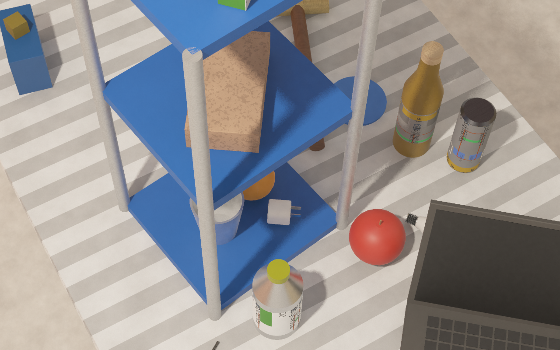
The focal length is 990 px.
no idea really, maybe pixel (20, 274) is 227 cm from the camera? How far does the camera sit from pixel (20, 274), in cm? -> 247 cm.
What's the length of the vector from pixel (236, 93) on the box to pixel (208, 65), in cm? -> 6 cm.
